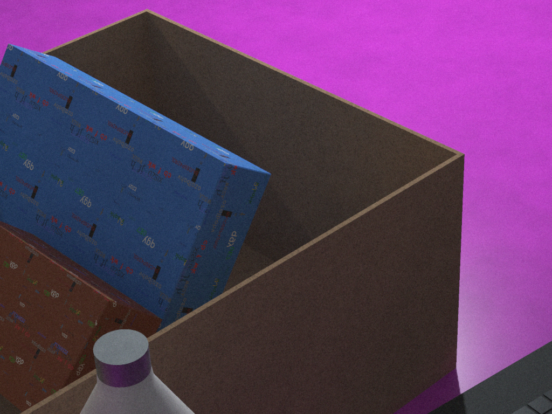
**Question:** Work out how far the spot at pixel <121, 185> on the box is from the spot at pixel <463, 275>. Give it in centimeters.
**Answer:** About 38.8 cm.

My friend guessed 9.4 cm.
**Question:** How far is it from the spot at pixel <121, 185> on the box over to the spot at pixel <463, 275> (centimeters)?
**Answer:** About 38.8 cm.

